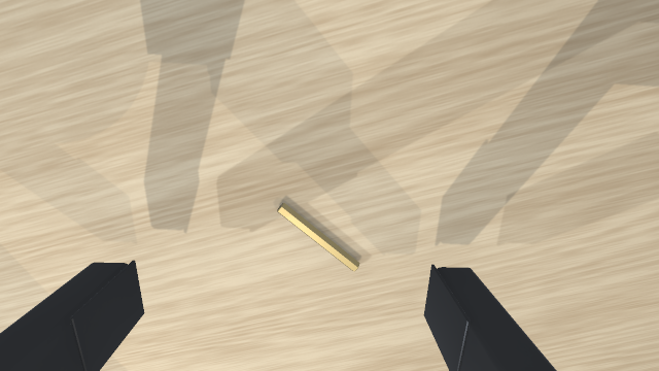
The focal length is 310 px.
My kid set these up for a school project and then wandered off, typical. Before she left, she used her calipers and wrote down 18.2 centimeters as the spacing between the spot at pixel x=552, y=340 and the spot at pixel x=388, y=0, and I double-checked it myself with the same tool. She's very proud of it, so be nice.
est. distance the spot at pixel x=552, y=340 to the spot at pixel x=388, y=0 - 18.2 centimeters
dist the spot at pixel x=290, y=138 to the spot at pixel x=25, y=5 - 10.7 centimeters
